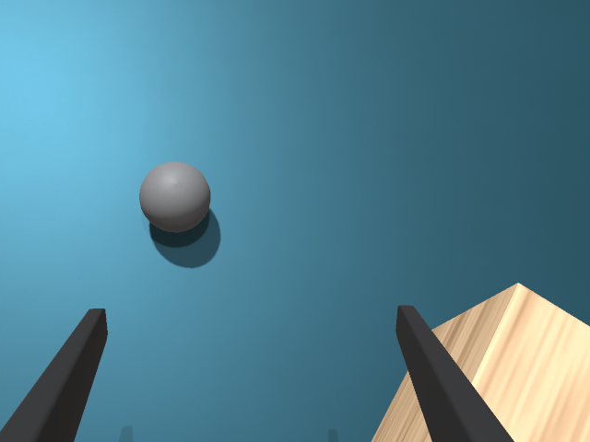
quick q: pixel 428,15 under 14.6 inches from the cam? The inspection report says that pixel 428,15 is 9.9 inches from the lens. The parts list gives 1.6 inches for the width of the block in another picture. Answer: yes
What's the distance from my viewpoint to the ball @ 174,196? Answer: 7.2 inches
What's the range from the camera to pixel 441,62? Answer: 9.6 inches
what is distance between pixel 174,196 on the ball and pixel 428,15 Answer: 5.2 inches
